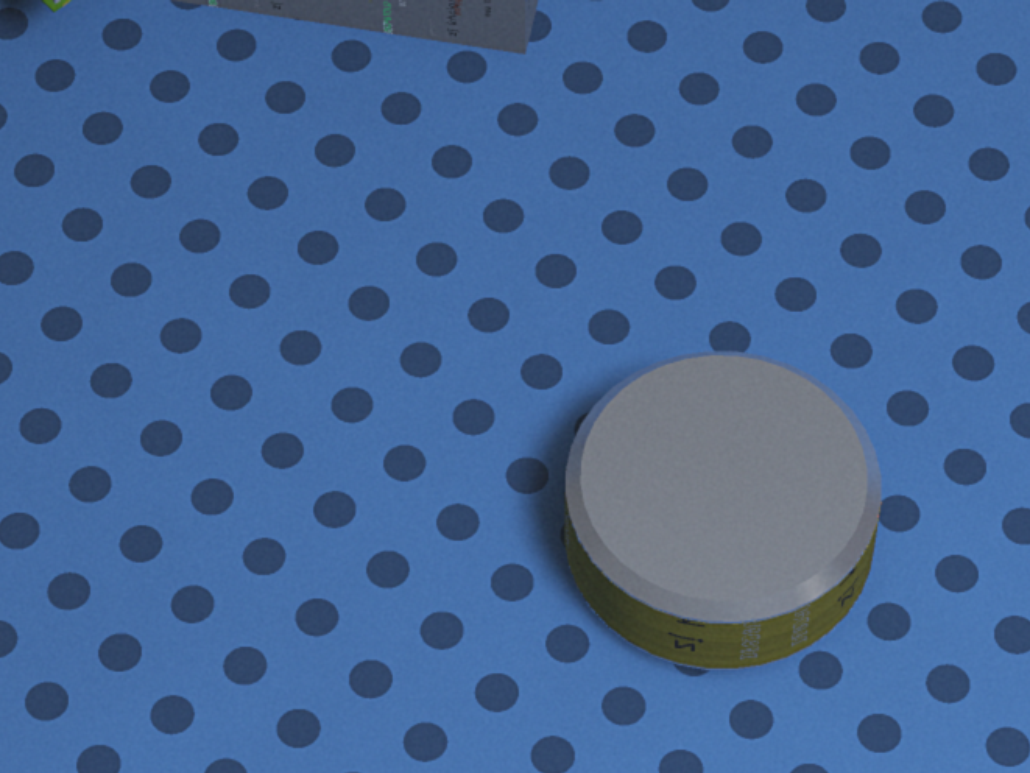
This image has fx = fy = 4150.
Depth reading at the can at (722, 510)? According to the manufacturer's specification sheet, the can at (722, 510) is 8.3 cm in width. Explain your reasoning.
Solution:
True size = 8.3 cm (as stated)
Edge pixels: (566, 505), (878, 515)
Size in pixels = √((878 - 566)² + (515 - 505)²) = 312 px
Depth = focal length × true size / size in pixels = 4150 × 8.3 / 312 = 110.4 cm
